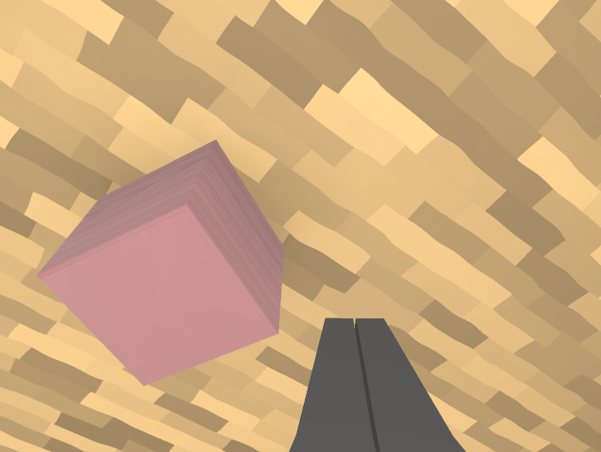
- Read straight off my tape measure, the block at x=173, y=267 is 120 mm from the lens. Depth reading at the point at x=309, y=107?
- ~145 mm.
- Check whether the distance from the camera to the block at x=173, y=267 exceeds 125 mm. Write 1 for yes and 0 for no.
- 0
